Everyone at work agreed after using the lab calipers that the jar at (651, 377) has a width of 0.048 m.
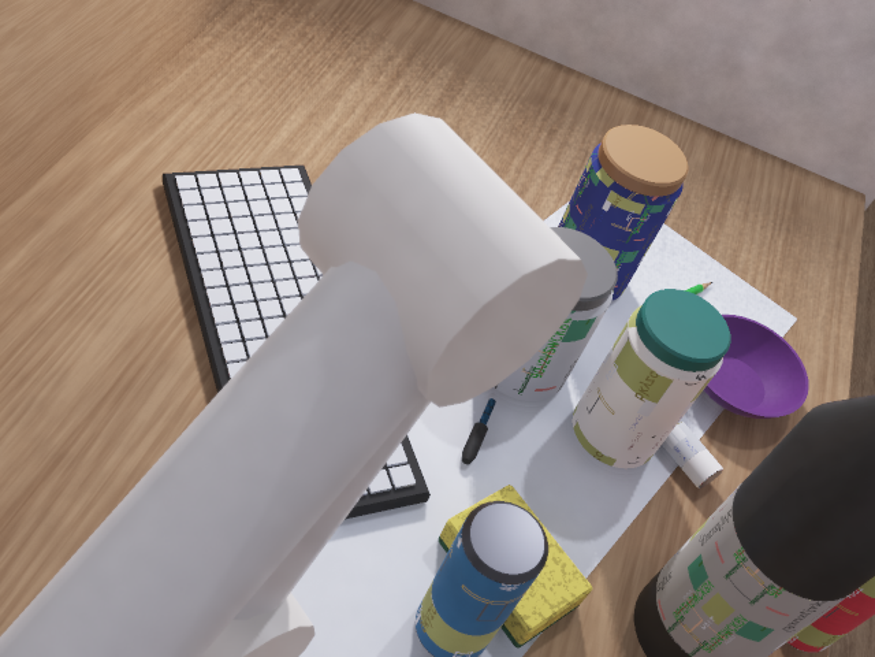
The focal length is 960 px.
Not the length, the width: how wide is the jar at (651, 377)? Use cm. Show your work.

True size = 4.8 cm (from the question)
No estimate is needed, so the answer is 4.8 cm.
